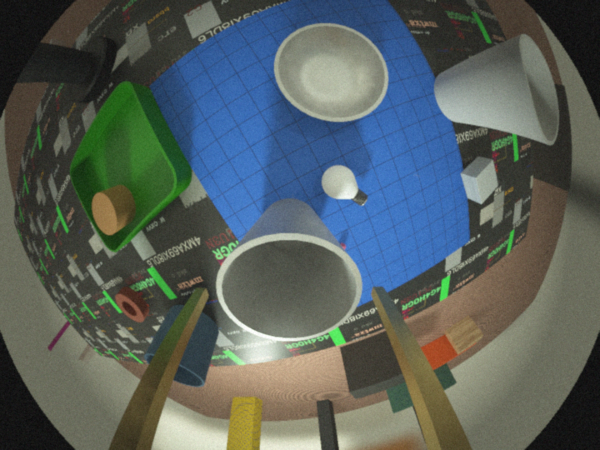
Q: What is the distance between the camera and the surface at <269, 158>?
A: about 6.2 inches
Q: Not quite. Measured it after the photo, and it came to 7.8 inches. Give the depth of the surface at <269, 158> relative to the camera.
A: 7.8 inches
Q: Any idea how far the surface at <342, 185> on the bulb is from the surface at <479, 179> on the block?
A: about 7.9 inches
